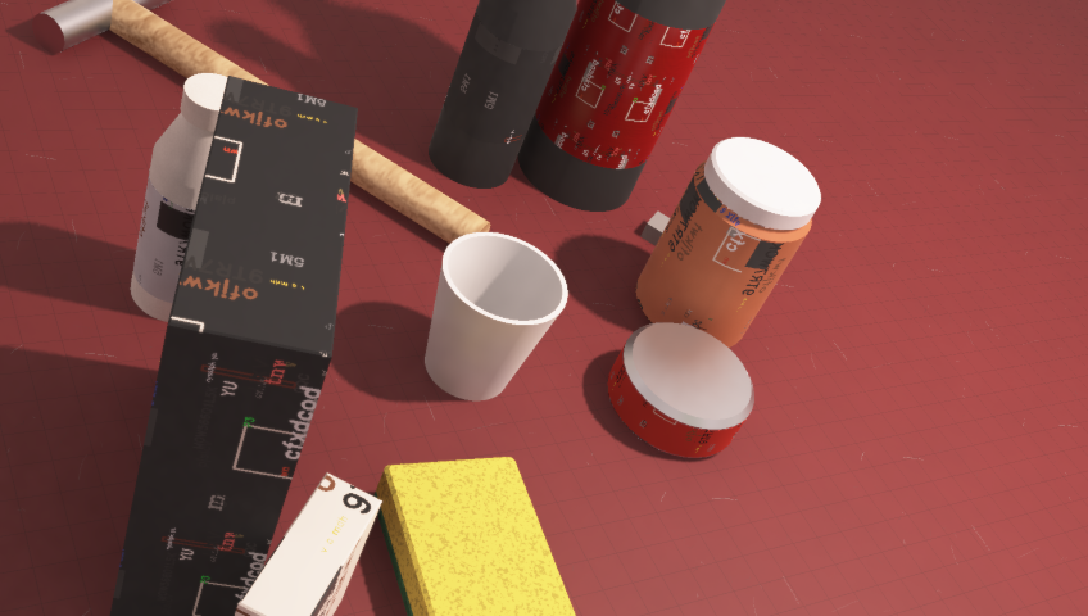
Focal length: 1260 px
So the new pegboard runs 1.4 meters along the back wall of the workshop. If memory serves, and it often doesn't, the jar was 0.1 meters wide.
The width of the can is 0.08 meters.
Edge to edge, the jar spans 0.08 meters.
